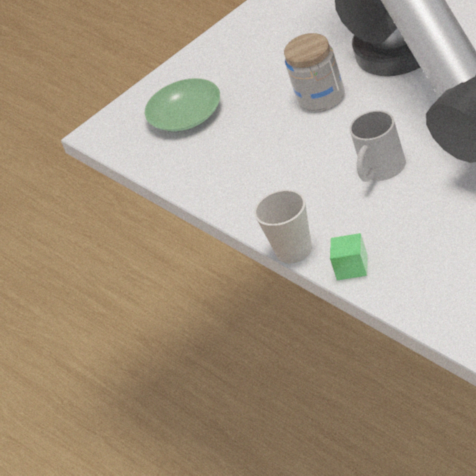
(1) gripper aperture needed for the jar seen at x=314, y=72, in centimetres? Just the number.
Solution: 8
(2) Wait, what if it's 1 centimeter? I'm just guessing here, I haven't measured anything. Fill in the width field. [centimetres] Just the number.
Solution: 8
